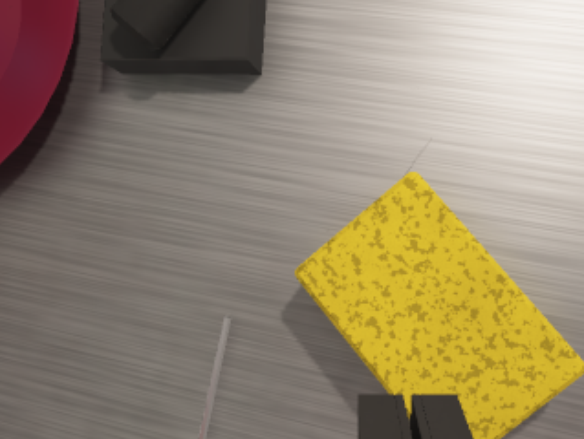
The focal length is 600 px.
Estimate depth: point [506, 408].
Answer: 0.205 m
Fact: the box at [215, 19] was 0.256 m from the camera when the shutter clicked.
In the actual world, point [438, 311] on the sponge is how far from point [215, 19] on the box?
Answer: 0.151 m
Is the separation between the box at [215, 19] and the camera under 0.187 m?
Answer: no
